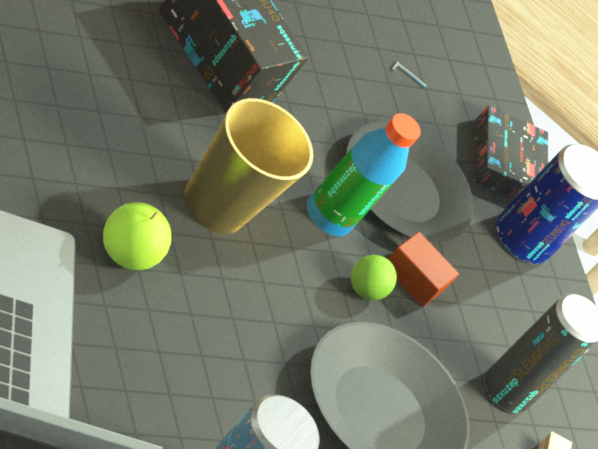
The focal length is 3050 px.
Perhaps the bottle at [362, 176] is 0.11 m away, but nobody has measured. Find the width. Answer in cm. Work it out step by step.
Distance ≈ 287.4 cm
Endpoints: (345, 155), (386, 191)
Span in pixels = sqrt((386 - 345)^2 + (191 - 155)^2) = 55 px
True span = distance * span in pixels / focal length = 287.4 * 55 / 3050 = 5.2 cm
